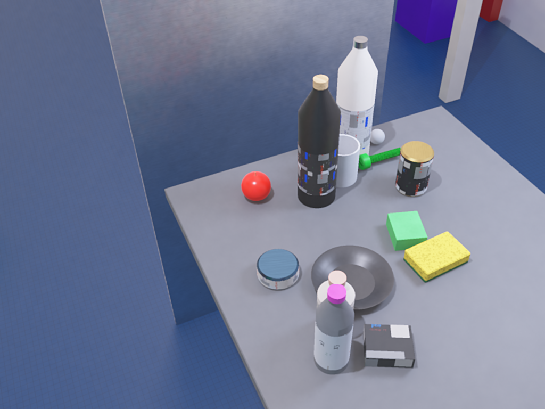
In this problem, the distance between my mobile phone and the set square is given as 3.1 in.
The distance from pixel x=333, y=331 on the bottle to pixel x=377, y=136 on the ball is 26.4 in.
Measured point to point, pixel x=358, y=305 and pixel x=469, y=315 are 8.3 in apart.
